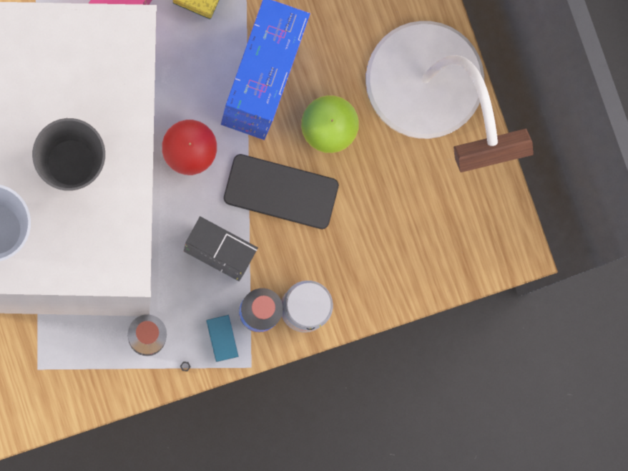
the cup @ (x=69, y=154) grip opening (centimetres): 8
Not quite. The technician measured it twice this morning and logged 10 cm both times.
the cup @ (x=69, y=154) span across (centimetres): 10
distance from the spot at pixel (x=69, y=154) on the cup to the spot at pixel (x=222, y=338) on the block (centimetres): 64
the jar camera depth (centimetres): 409
